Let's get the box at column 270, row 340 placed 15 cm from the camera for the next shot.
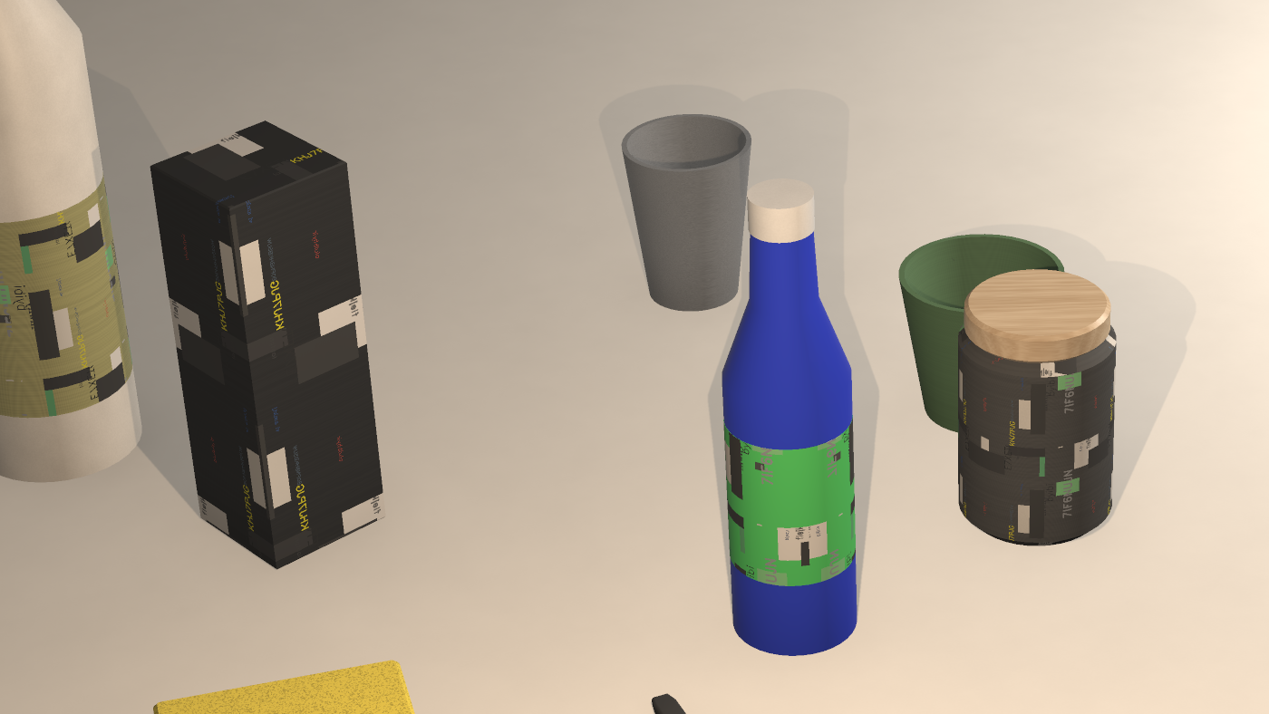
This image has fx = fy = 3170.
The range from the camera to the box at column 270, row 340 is 153 cm.
